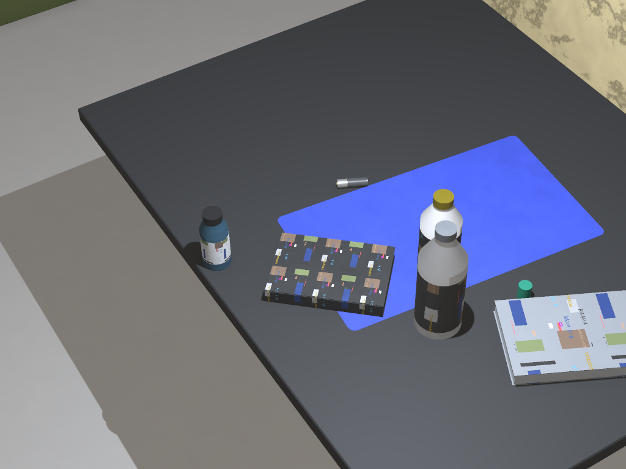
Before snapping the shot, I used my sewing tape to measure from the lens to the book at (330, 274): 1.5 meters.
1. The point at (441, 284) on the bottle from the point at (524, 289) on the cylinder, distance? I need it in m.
About 0.15 meters.
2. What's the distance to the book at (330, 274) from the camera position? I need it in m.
1.5 meters.
